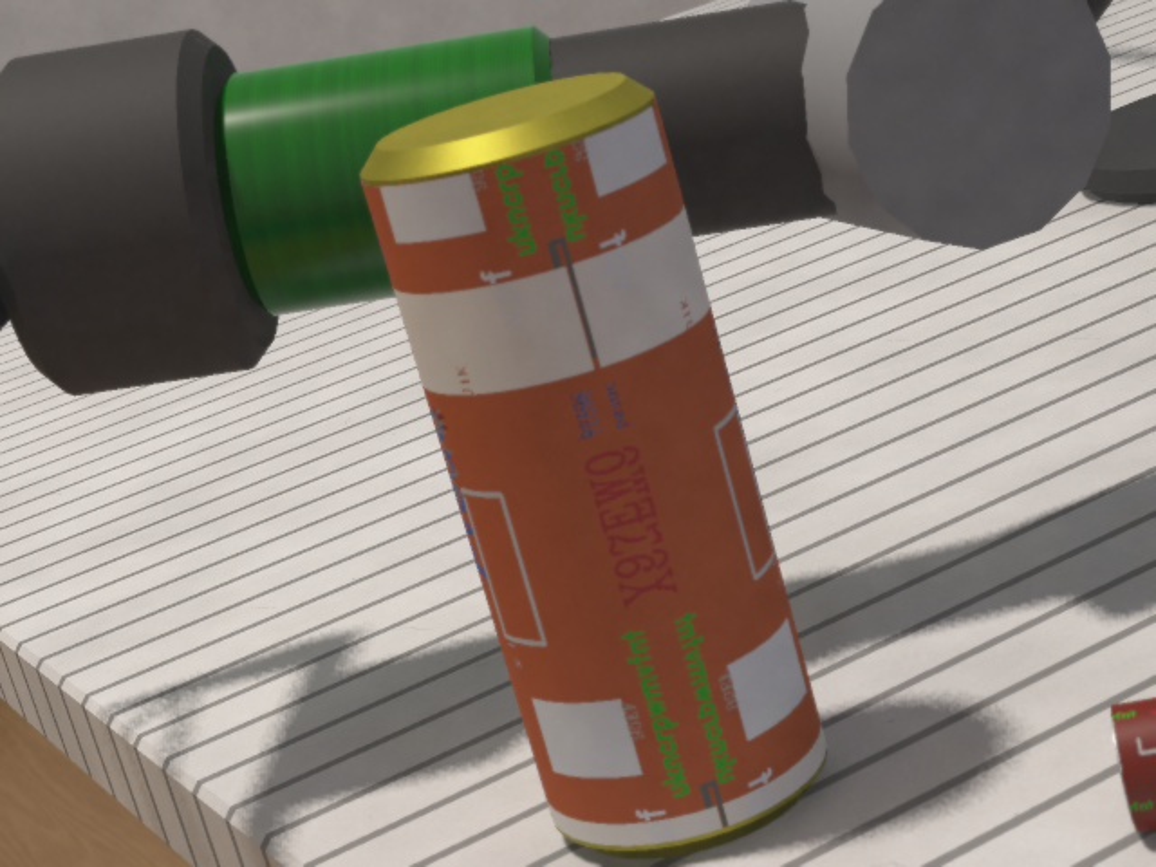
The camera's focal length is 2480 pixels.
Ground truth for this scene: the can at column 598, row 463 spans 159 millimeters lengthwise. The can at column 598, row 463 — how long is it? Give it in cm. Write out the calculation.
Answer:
Physical span = 15.9 cm (as stated)
So the length is 15.9 cm.
